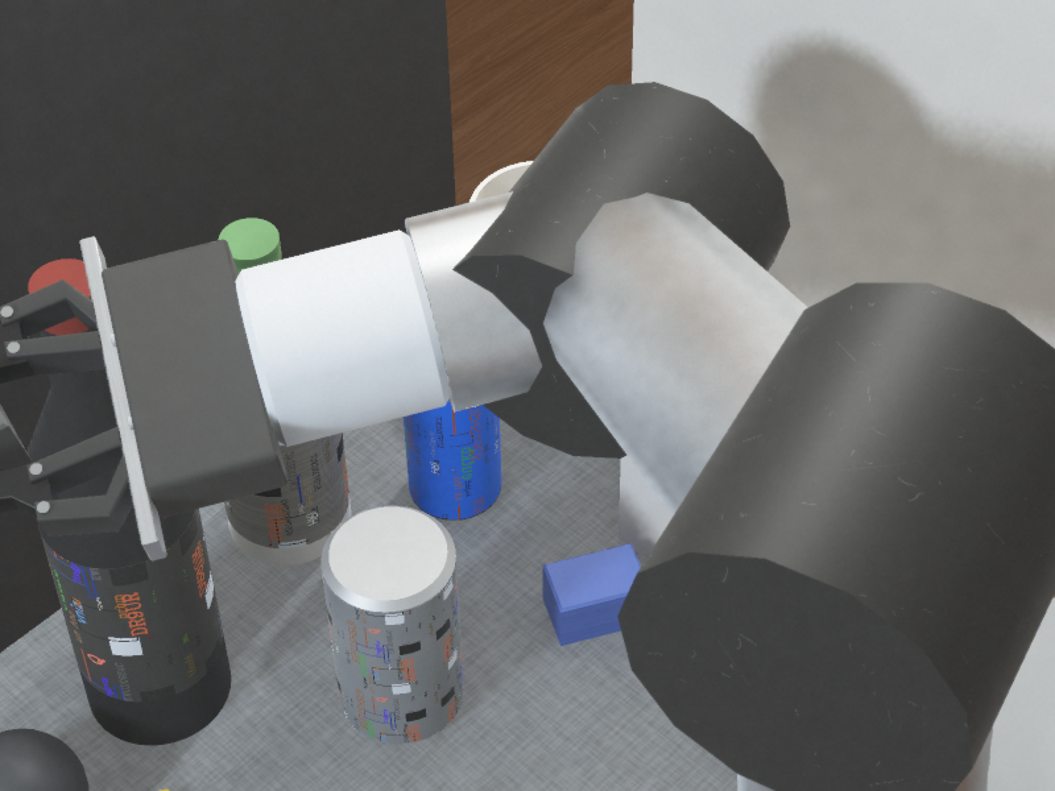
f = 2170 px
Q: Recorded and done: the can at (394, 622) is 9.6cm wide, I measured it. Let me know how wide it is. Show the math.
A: Physical size = 9.6 cm, as given
There's nothing to calculate: the width is 9.6 cm.
